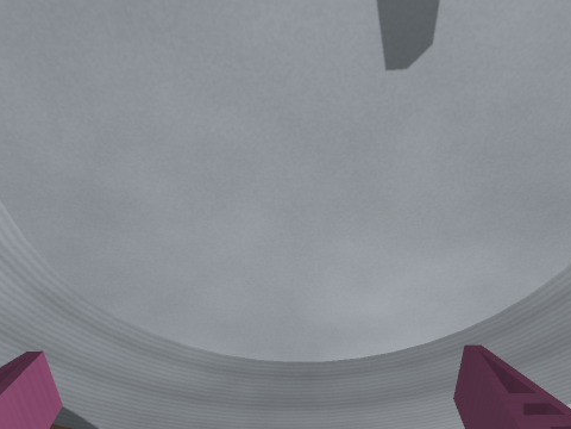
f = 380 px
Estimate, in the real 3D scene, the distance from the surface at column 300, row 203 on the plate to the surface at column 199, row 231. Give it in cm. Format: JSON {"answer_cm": 2.7}
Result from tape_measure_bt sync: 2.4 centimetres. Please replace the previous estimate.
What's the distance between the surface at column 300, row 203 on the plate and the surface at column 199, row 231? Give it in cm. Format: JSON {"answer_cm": 2.4}
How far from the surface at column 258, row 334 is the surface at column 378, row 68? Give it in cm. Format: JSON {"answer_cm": 8.6}
